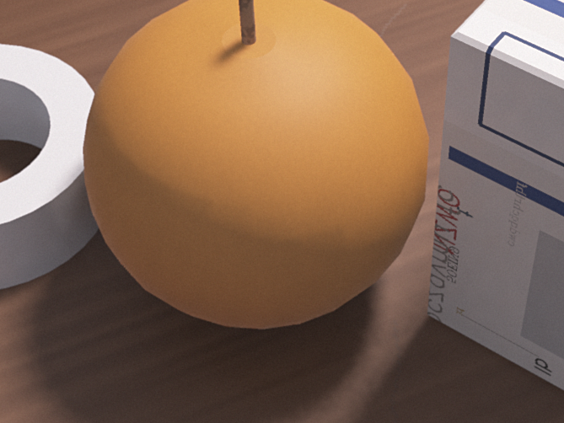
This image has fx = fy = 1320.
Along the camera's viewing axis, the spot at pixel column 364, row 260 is 0.231 m out.
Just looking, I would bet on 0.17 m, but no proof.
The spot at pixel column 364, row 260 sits 0.231 m from the camera.
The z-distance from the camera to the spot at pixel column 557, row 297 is 0.229 m.
